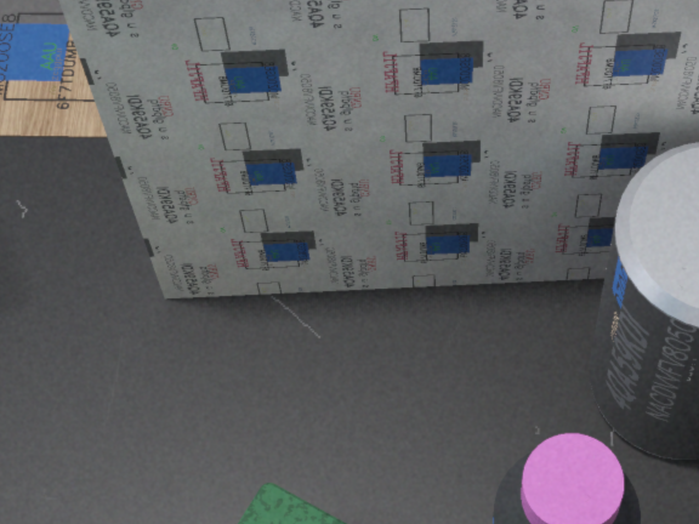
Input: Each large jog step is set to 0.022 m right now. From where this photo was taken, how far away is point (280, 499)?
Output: 0.567 m
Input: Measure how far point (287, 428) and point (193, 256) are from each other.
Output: 0.072 m
